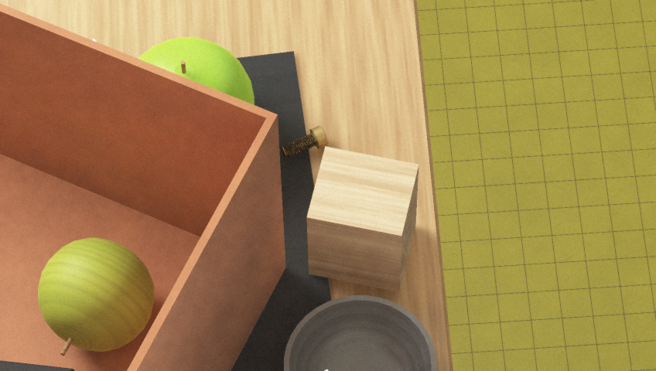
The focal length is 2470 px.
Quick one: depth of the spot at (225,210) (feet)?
about 4 feet
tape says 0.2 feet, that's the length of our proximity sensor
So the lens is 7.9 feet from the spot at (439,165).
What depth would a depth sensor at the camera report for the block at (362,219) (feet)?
about 4.3 feet
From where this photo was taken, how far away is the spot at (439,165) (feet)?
7.9 feet
